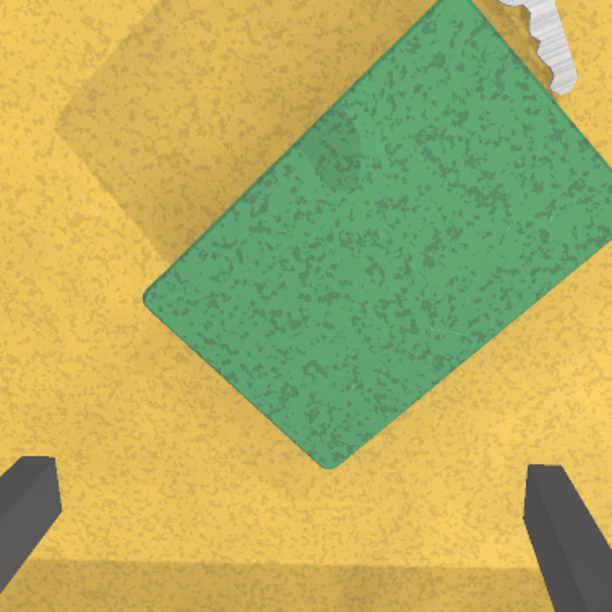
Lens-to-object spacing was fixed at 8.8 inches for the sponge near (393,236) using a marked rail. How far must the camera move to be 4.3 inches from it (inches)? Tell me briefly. That would be 4.5 inches.
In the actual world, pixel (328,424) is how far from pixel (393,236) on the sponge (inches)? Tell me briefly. 2.9 inches
